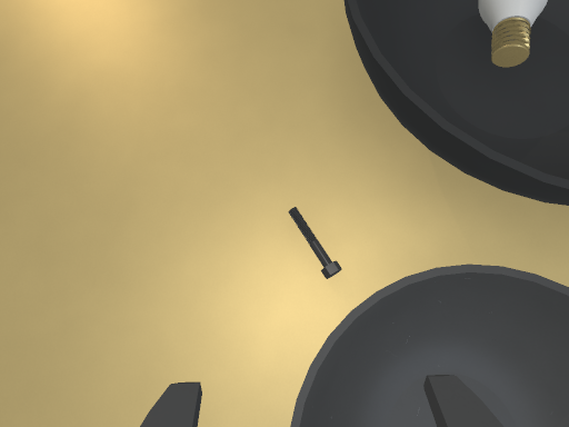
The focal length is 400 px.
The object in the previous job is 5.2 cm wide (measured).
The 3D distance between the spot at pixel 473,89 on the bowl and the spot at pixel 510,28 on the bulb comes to 3.2 cm.
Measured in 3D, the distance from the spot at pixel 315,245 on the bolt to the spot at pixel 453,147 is 7.9 cm.
